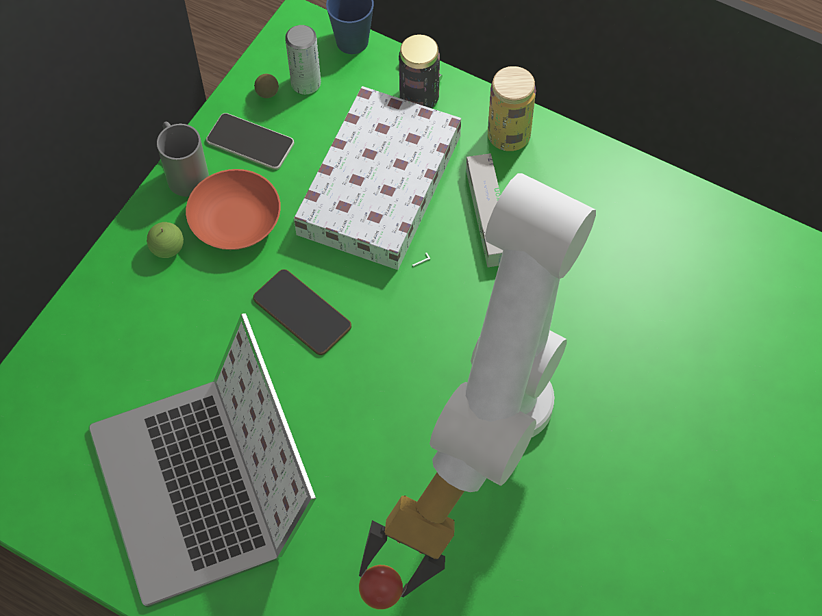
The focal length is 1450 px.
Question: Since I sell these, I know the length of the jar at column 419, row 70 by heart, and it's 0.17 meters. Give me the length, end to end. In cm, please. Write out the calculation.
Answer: Actual span ≈ 17.0 cm (from the question)
Answer: 17.0 cm
